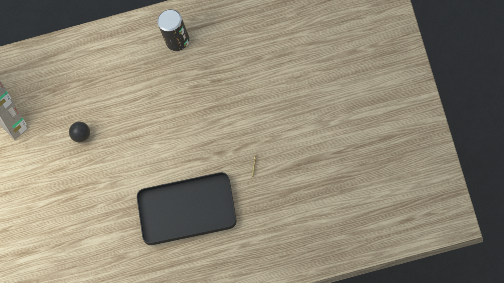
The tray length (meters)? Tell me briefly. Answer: Roughly 0.25 metres at its longest.
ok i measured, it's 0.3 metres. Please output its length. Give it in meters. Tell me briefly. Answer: 0.3 metres end to end.
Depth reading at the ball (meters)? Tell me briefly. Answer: 6.29 metres from the camera.
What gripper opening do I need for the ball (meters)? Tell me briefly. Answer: 0.07 metres
